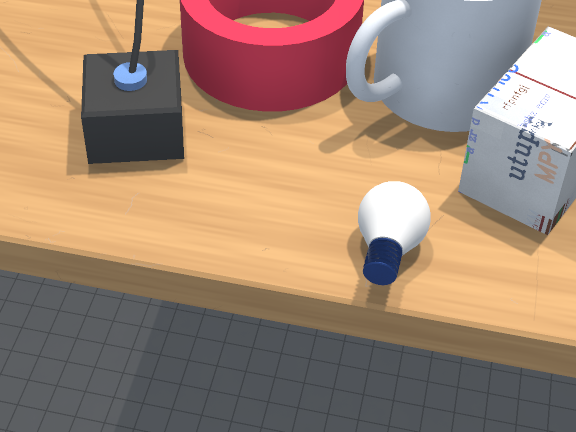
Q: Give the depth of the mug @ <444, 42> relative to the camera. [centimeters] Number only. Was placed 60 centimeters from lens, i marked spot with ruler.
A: 60
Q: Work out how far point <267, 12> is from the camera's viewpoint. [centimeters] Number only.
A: 71.4
